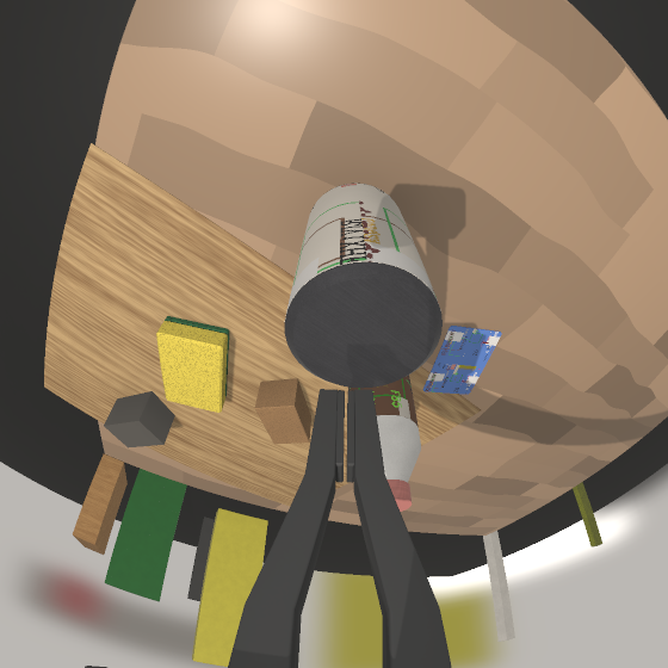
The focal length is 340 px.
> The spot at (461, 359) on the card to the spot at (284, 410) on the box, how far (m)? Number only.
0.172
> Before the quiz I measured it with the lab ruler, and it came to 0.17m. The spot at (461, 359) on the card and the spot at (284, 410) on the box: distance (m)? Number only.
0.17
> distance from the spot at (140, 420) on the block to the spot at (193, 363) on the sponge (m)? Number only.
0.114
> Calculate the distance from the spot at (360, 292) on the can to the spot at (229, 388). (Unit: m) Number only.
0.257
